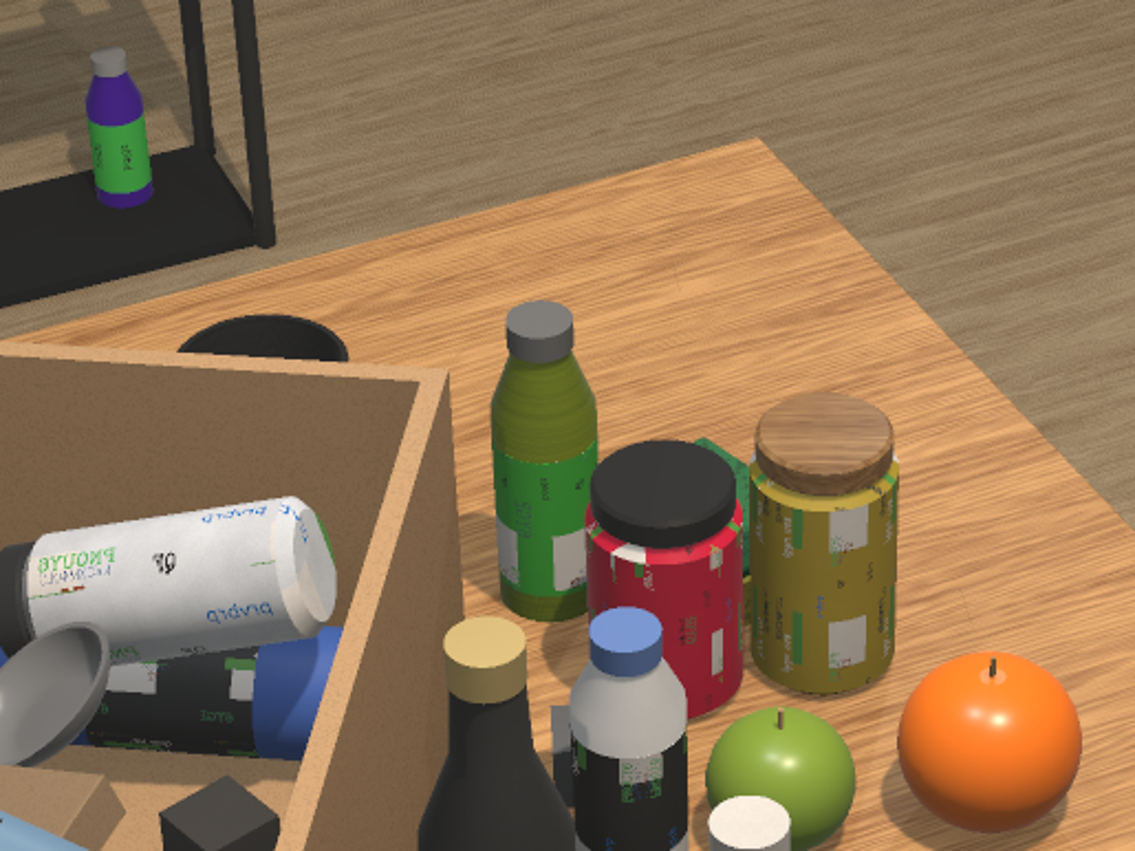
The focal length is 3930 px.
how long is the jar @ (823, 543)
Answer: I make the jar @ (823, 543) about 0.14 m.
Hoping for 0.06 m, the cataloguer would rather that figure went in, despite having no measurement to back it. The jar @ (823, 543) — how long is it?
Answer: around 0.14 m
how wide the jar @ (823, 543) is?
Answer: Roughly 0.06 m.
